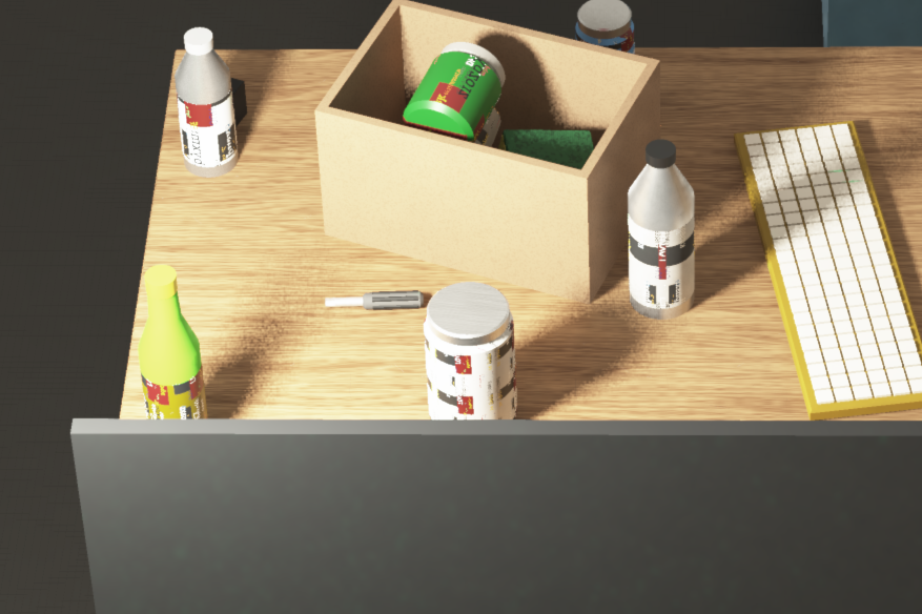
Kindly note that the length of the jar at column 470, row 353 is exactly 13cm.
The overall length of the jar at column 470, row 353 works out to 13cm.
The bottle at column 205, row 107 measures 6cm across.
